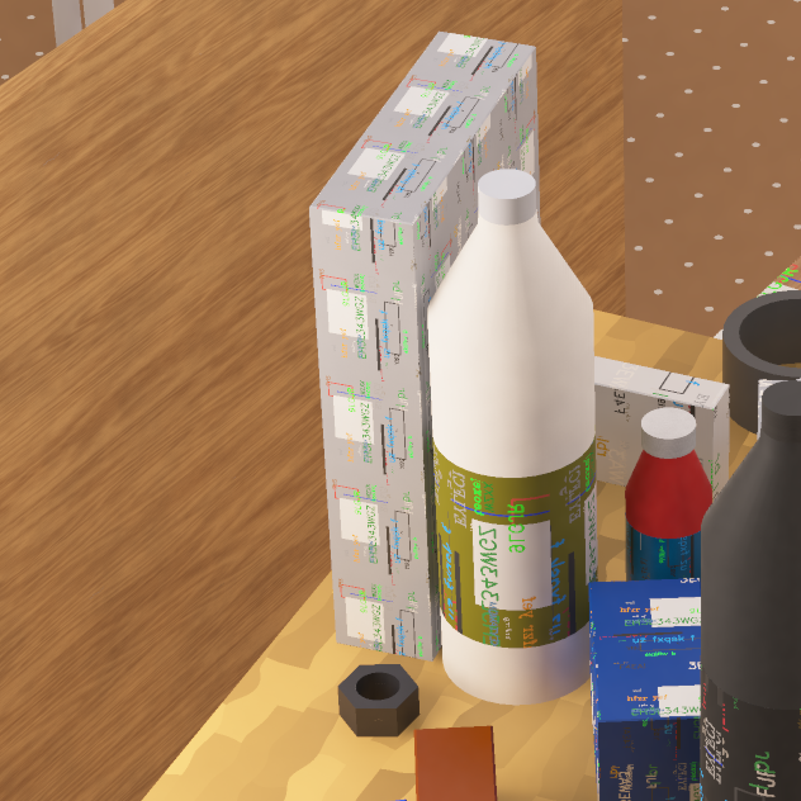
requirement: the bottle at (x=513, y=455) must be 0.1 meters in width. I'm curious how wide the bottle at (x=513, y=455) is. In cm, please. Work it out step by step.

Distance from the camera ≈ 214.0 cm
Edges: (432, 440), (594, 433)
Size in pixels = sqrt((594 - 432)^2 + (440 - 433)^2) = 162 px
Focal length ≈ 4000 px
True size = distance from the camera * size in pixels / focal length = 214.0 * 162 / 4000 = 8.7 cm
